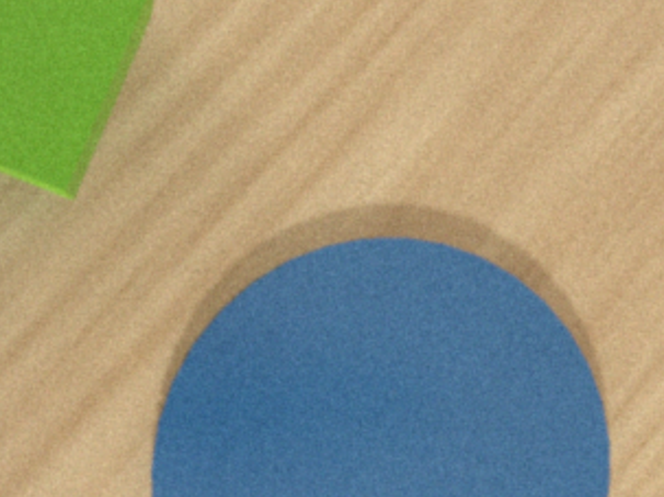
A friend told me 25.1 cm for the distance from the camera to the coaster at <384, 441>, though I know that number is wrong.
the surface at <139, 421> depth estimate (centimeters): 22.8
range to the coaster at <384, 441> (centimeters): 23.3
